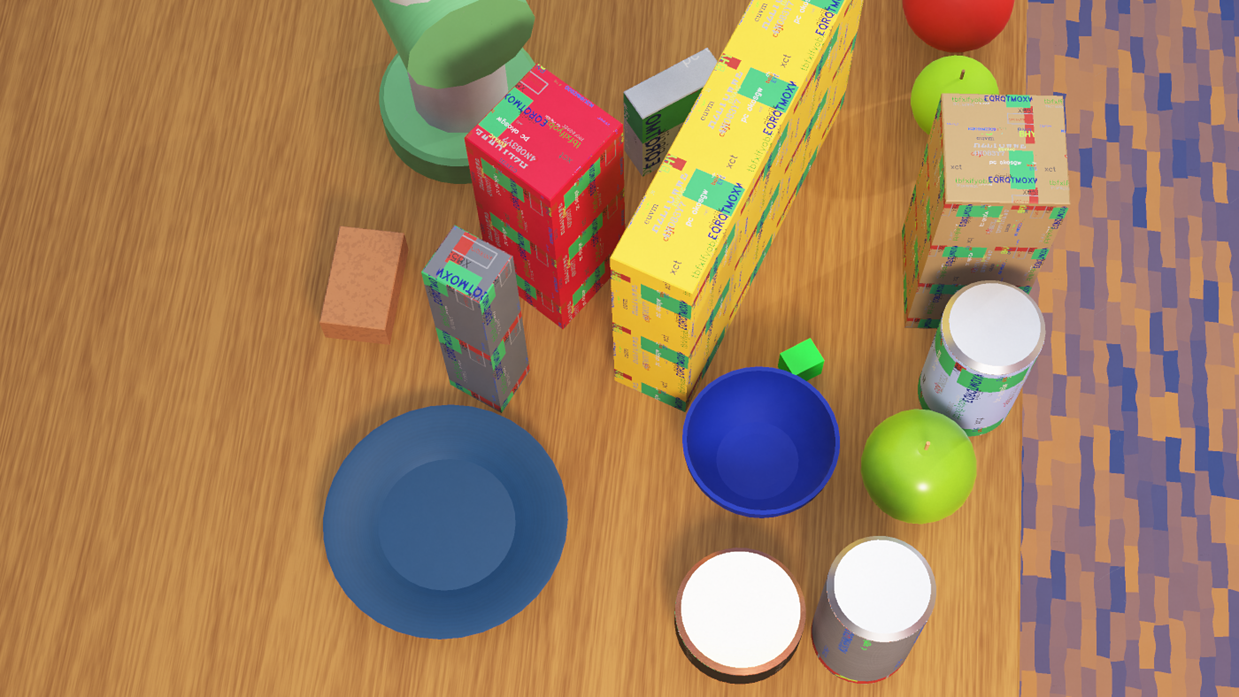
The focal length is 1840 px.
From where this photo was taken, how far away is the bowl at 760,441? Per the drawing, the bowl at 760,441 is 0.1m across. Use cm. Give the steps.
Actual size = 10.0 cm (from the question)
Endpoints: (696, 398), (825, 484)
Apparent size = sqrt((825 - 696)^2 + (484 - 398)^2) = 155 px
Depth = focal length * actual size / apparent size = 1840 * 10.0 / 155 = 118.7 cm
